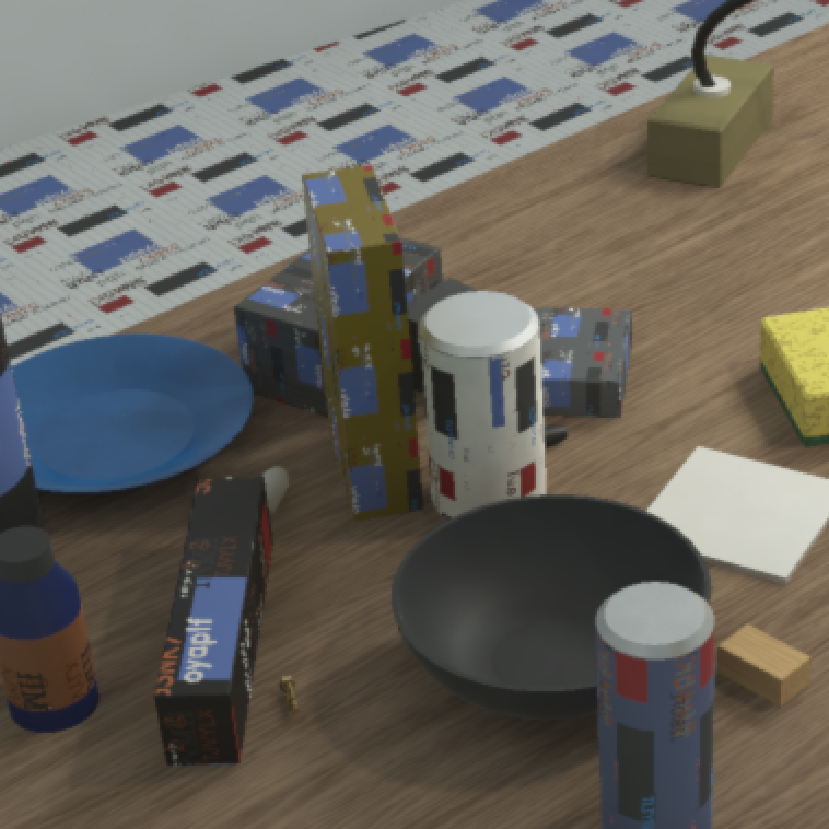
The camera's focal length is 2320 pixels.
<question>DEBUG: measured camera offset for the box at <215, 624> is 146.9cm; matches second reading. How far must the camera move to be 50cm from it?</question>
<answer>96.9cm</answer>
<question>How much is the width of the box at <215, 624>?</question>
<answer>5.6cm</answer>
